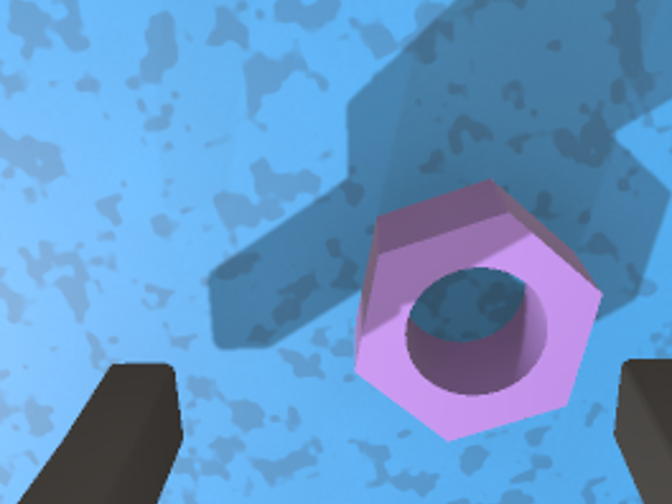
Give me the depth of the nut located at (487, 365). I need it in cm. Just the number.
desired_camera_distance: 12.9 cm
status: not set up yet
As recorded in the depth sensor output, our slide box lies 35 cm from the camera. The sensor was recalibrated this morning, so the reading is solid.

12.3

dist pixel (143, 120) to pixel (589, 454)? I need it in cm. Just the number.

9.4

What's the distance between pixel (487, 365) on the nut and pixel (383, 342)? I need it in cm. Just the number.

2

